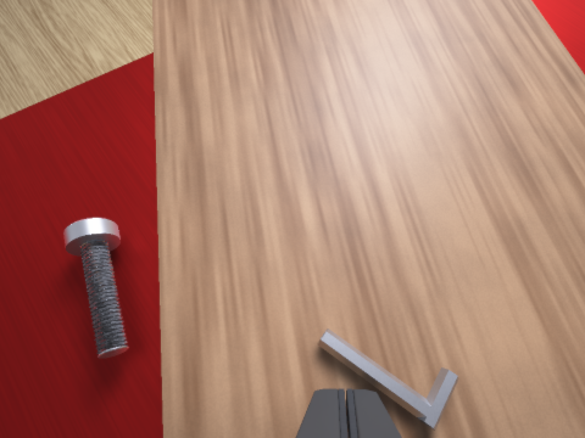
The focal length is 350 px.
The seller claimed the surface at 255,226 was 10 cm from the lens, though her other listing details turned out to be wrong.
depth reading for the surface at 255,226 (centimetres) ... 16
